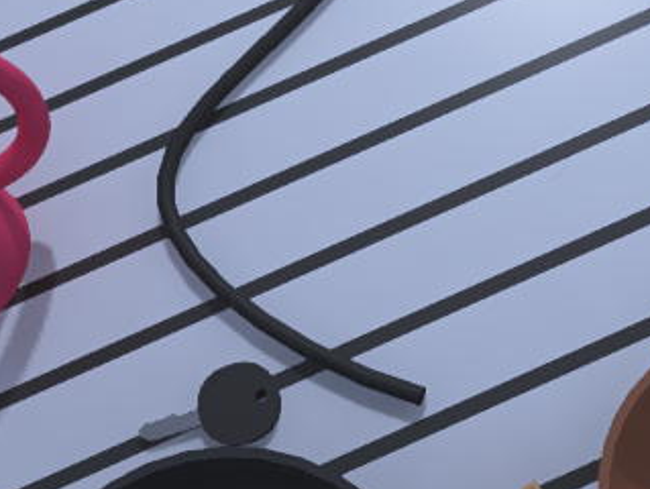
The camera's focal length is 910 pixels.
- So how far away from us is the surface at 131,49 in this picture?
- 14.5 inches.
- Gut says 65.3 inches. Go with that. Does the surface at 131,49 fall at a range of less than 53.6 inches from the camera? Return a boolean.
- true
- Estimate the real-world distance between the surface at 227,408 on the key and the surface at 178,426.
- Roughly 0.7 inches in a straight line.
